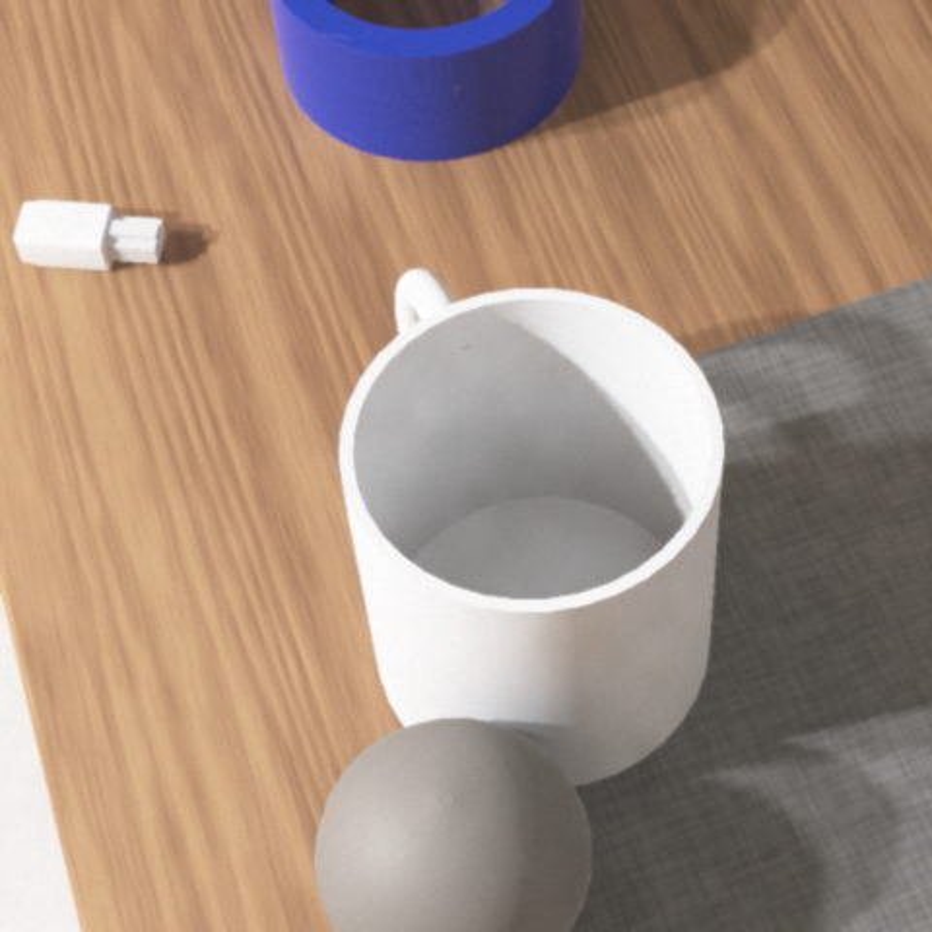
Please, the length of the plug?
1.7 inches.
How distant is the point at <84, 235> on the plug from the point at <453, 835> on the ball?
9.9 inches.
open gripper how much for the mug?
3.5 inches.
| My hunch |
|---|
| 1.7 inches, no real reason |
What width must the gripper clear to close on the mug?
3.5 inches.
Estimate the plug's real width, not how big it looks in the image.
0.8 inches.
